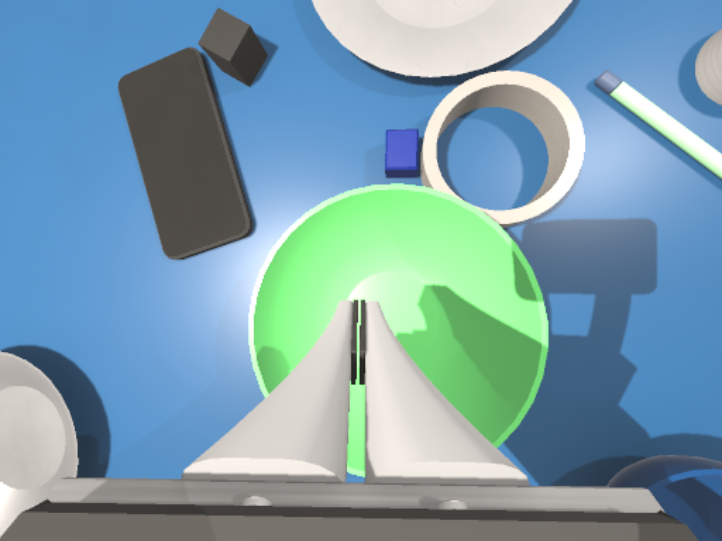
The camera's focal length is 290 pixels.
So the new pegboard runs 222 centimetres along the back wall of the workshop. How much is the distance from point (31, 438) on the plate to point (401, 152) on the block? 37 centimetres
